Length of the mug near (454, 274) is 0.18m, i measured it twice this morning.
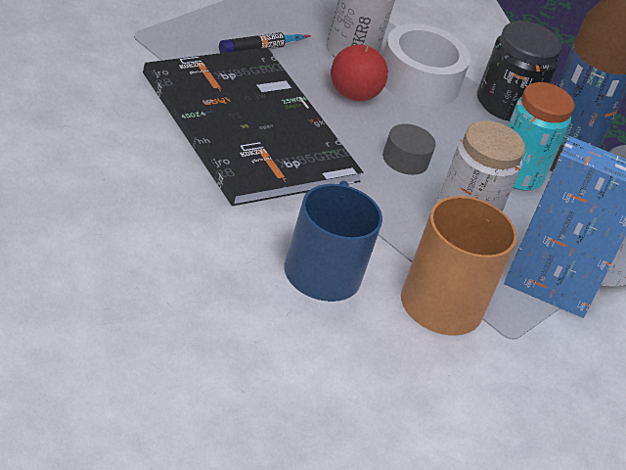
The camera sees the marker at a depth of 2.14m.
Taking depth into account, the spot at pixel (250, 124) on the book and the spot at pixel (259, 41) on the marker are 0.21m apart.
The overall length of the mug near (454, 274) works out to 0.18m.
